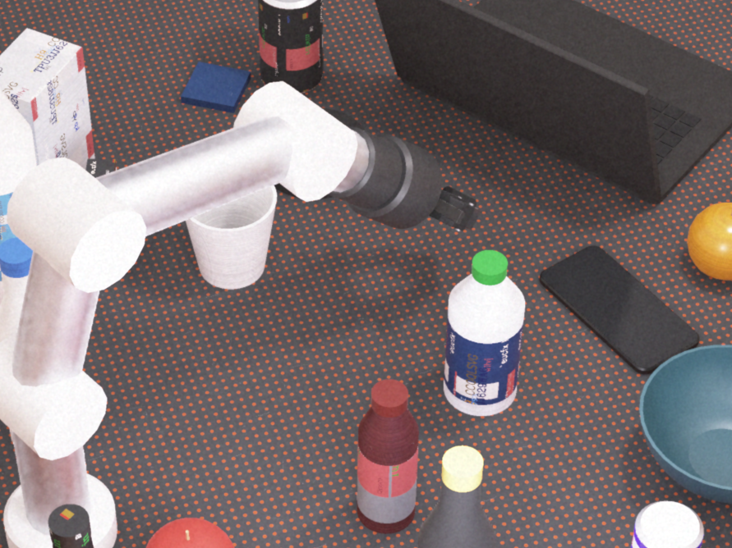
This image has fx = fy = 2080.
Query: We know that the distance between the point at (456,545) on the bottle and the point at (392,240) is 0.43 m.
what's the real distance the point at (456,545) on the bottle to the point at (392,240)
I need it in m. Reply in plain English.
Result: Based on your figure, 0.43 m.
